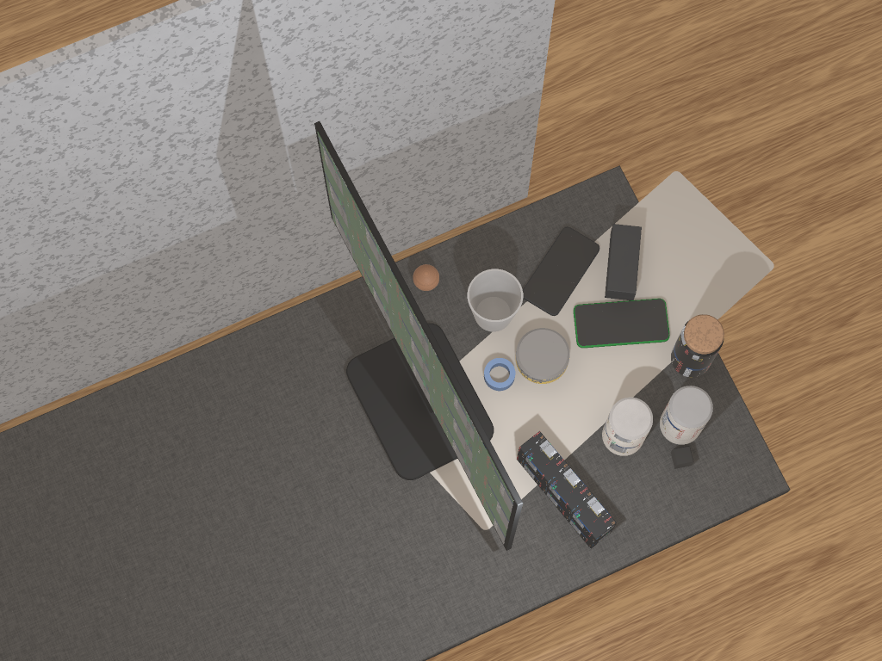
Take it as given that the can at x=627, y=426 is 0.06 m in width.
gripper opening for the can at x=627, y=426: 0.06 m
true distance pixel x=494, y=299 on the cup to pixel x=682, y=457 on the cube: 0.37 m
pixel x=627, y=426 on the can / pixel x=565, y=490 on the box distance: 0.13 m
